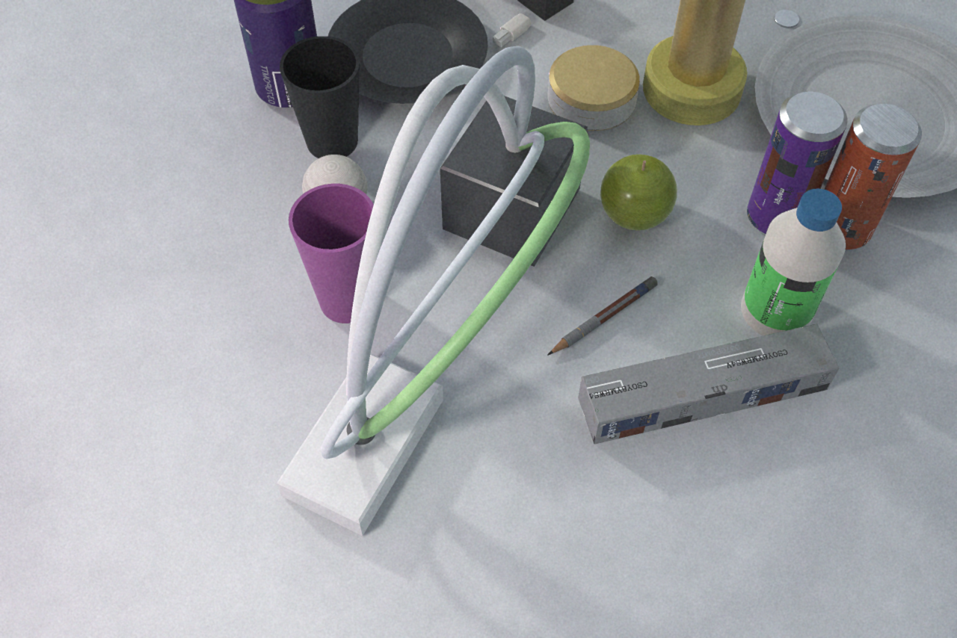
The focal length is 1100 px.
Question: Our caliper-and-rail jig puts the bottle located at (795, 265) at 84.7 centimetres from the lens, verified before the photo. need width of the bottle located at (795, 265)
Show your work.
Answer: Depth = 84.7 cm, as given
Edge pixels: (761, 247), (831, 279)
Span in pixels = √((831 - 761)² + (279 - 247)²) = 77 px
True span = depth × span in pixels / focal length = 84.7 × 77 / 1100 = 5.9 cm
